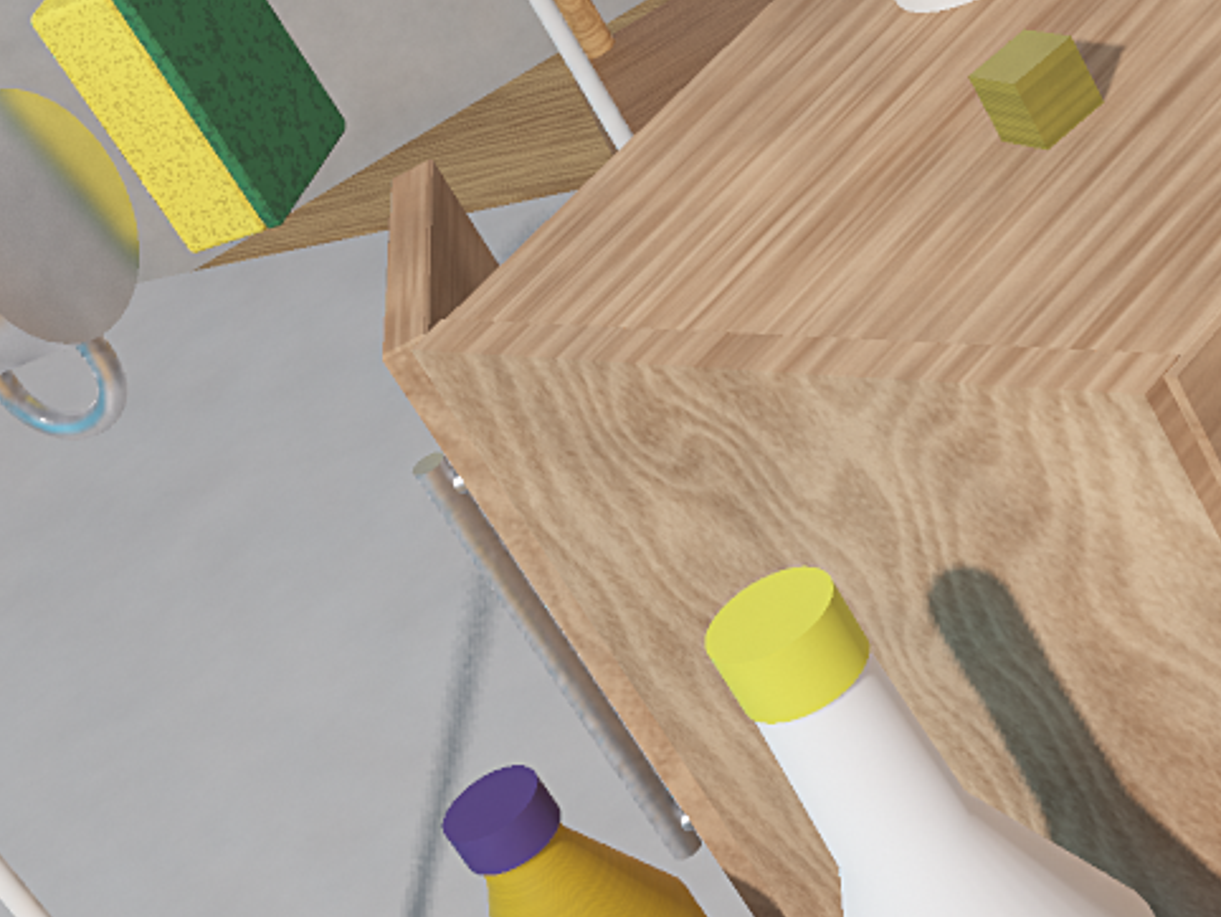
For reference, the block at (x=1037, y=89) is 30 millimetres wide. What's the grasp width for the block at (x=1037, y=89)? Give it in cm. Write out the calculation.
True span = 3.0 cm (given)
Answer: 3.0 cm
